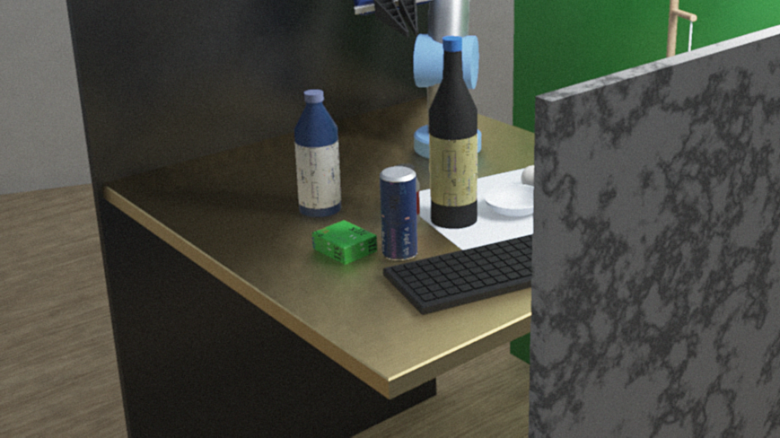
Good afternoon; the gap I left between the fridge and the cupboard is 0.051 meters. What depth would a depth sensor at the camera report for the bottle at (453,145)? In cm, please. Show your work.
Actual span ≈ 30.7 cm
Opposite edges: (453, 36), (453, 229)
Span in pixels = 229 - 36 = 193 px
Focal length ≈ 1040 px
Distance = focal length · actual span / span in pixels = 1040 · 30.7 / 193 = 165.4 cm
